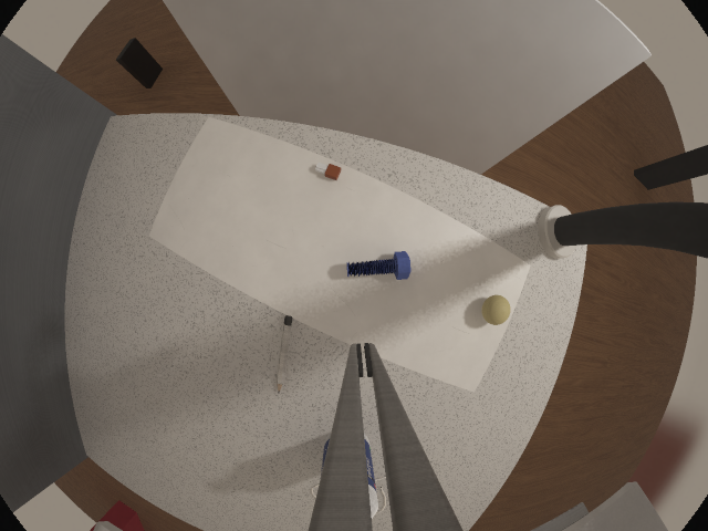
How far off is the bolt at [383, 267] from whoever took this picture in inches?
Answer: 12.7
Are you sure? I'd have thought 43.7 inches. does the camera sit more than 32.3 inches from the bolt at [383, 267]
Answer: no
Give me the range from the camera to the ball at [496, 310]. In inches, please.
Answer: 12.3
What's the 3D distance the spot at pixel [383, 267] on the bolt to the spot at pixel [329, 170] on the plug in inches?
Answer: 5.8
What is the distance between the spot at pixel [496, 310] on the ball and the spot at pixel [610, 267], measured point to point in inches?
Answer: 69.9
